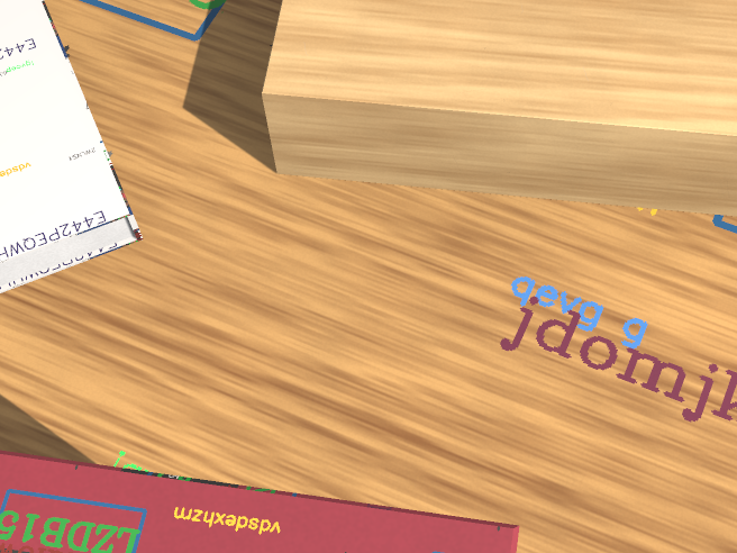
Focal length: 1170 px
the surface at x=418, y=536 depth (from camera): 15.7 cm
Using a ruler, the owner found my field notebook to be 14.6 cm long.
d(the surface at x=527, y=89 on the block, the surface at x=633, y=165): 4.4 cm
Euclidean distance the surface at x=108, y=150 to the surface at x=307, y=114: 8.4 cm
